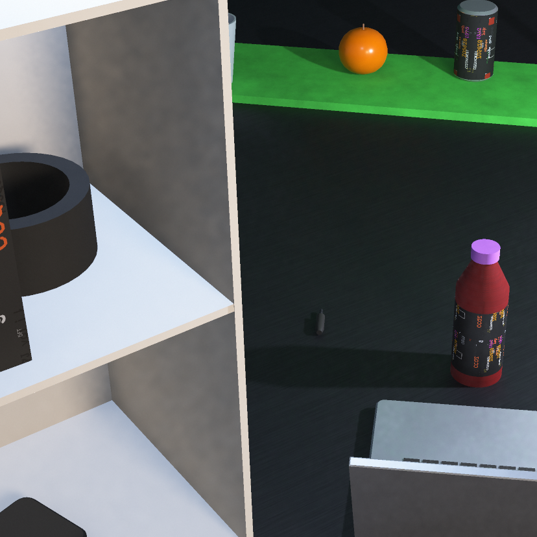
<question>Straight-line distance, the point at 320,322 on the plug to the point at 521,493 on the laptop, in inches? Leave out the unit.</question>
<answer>20</answer>
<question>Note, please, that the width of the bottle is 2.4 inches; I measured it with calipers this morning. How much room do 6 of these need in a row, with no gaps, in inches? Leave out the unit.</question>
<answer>14.4</answer>
